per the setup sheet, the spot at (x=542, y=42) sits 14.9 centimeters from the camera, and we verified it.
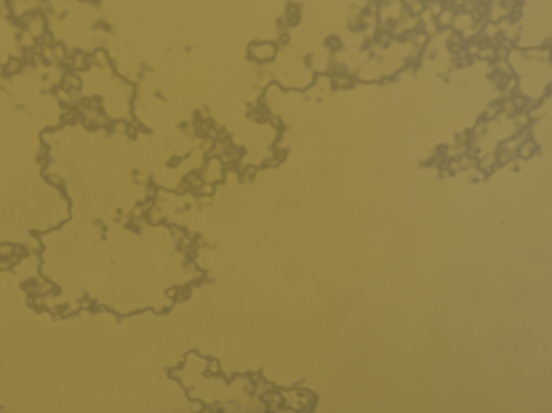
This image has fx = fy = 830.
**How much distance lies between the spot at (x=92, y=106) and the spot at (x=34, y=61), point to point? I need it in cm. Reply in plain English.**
The Euclidean distance from the spot at (x=92, y=106) to the spot at (x=34, y=61) measures 1.2 centimeters.

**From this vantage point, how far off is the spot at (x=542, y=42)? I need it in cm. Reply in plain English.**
Measured from the camera, the spot at (x=542, y=42) is 14.9 centimeters away.

